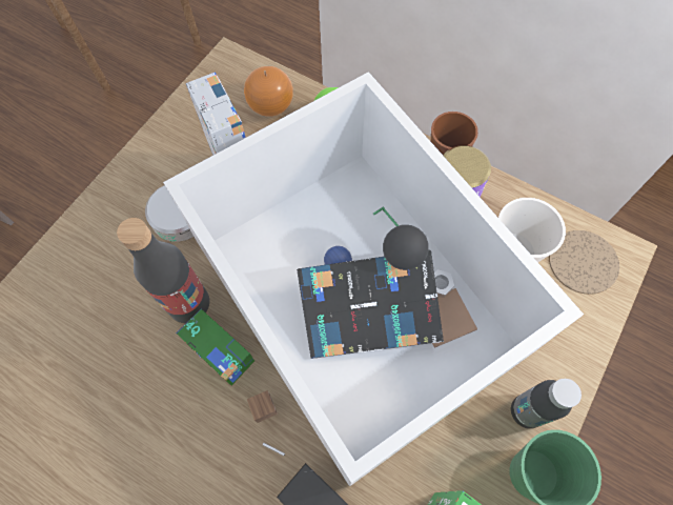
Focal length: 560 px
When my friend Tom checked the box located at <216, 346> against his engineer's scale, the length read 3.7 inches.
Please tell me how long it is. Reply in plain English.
Along its longest axis, the box located at <216, 346> measures 3.7 inches.
